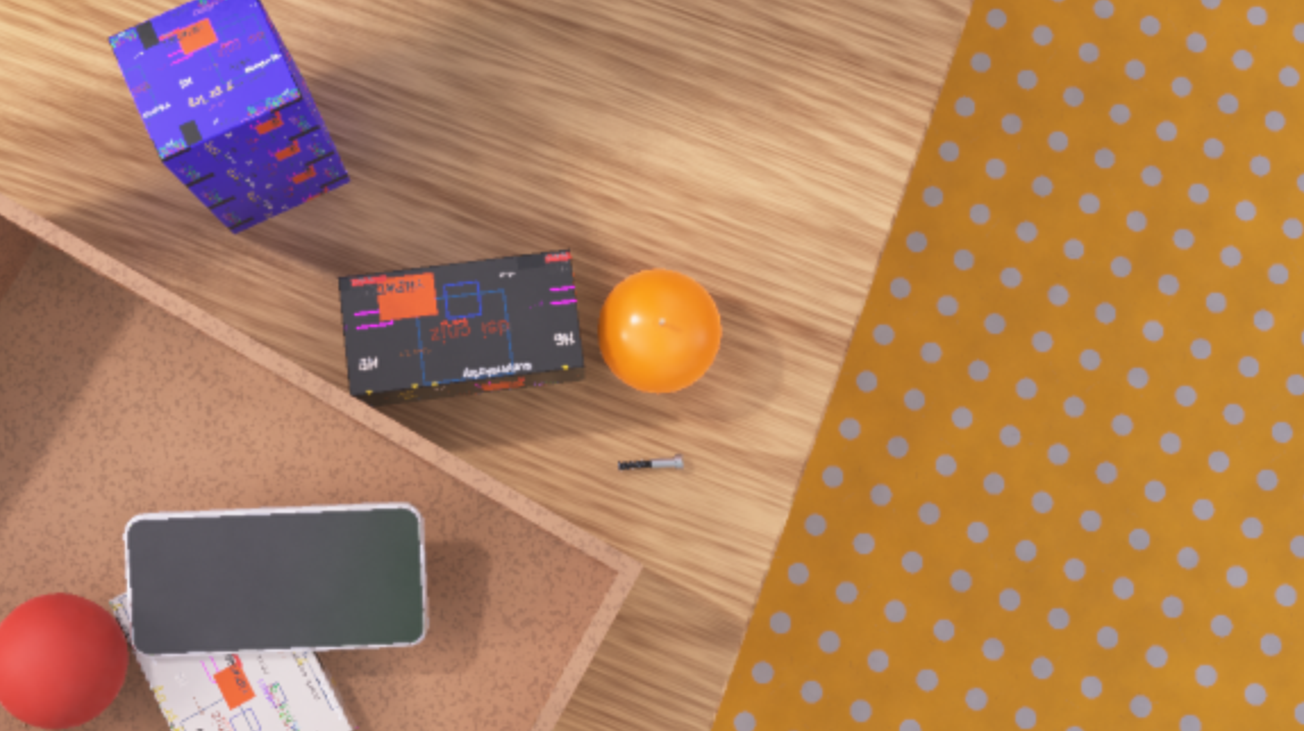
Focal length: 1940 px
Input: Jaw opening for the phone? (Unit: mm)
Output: 78 millimetres
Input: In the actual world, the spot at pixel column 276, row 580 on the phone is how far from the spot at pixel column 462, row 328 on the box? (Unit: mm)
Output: 168 millimetres
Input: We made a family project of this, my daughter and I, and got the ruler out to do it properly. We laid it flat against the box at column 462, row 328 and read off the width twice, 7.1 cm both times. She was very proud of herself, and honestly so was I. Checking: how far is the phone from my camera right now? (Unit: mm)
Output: 1042 millimetres
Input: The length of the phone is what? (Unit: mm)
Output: 160 millimetres
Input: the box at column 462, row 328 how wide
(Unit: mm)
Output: 71 millimetres
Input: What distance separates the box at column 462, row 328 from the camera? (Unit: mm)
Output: 1046 millimetres
